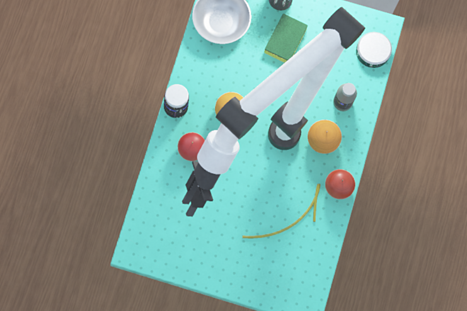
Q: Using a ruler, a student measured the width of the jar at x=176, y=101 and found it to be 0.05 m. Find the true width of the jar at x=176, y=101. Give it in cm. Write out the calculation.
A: Actual size = 5.0 cm, as given
No estimate is needed, so the answer is 5.0 cm.
